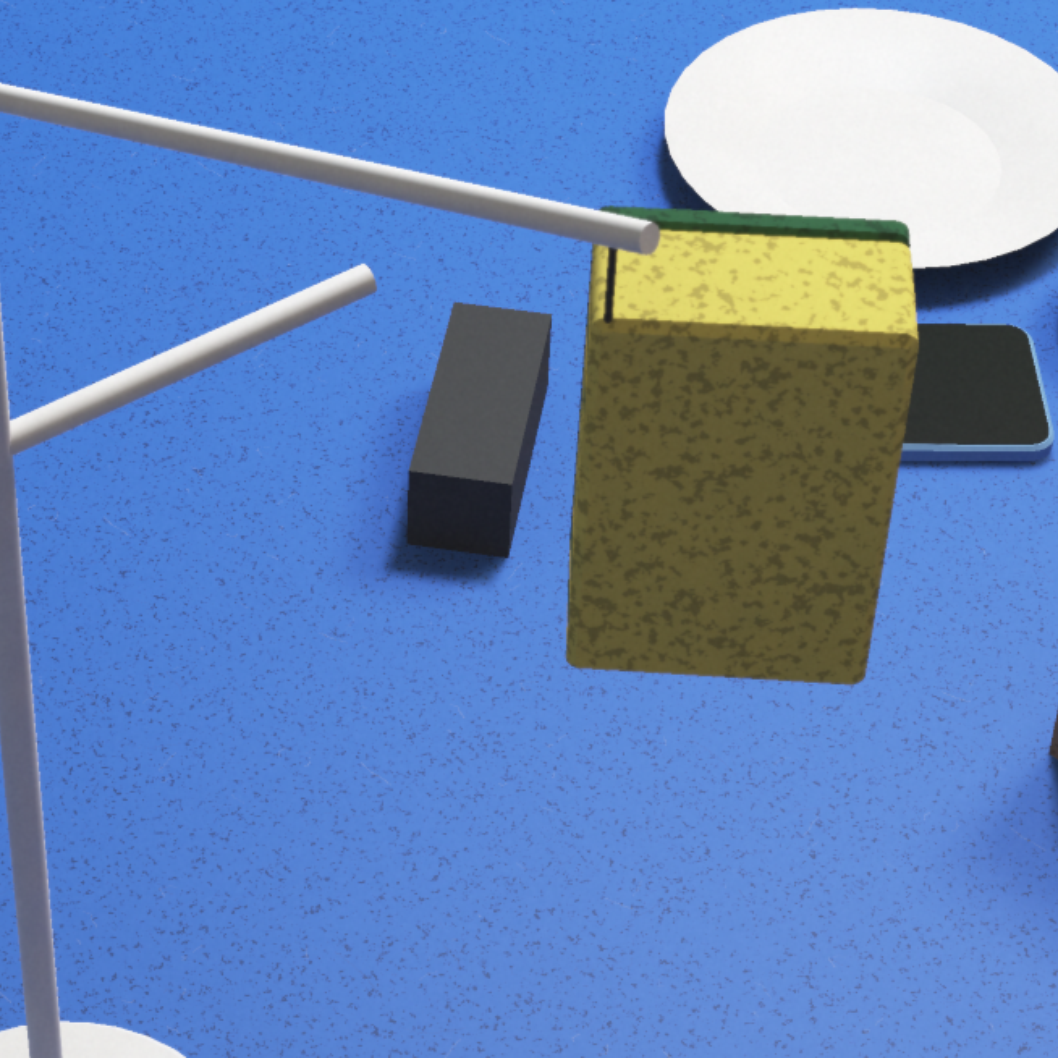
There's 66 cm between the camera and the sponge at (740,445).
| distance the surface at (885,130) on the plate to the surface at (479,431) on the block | 29 cm. |
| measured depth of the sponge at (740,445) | 66 cm. |
